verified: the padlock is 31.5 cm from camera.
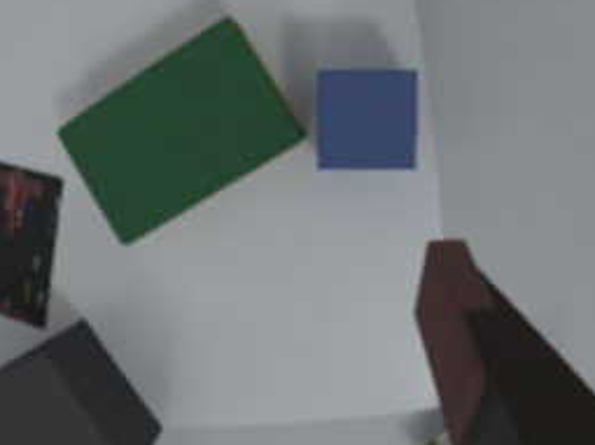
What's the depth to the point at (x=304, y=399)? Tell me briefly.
It's 30.5 cm away.
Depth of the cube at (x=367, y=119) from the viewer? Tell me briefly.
About 23.7 cm from the camera.
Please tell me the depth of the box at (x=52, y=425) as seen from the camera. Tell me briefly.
I'd estimate 26.5 cm.
